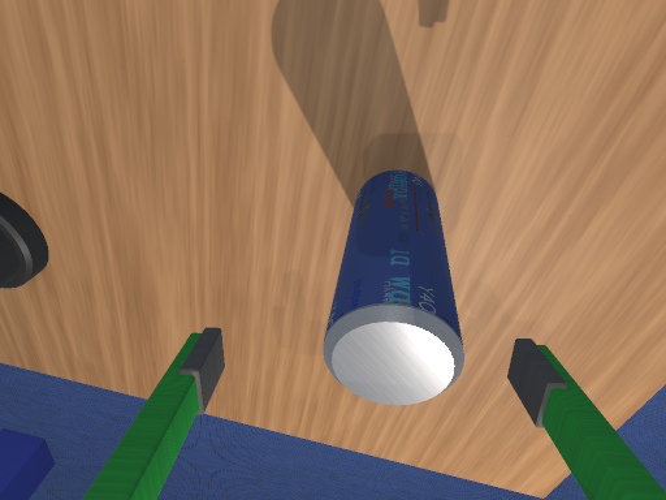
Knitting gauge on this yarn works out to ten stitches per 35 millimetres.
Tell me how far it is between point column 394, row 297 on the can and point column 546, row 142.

About 152 millimetres apart.

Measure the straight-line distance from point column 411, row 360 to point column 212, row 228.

Roughly 195 millimetres.

